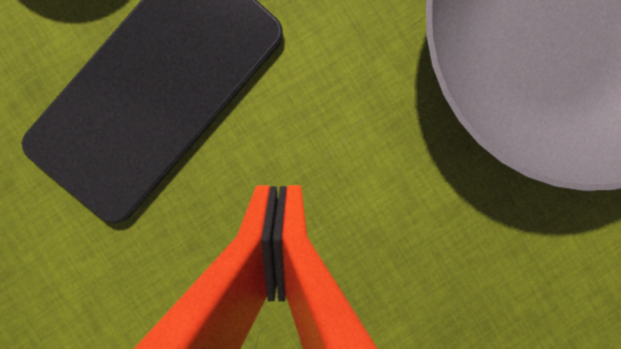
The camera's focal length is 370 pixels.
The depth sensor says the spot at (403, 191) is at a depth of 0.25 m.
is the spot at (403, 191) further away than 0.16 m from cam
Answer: yes
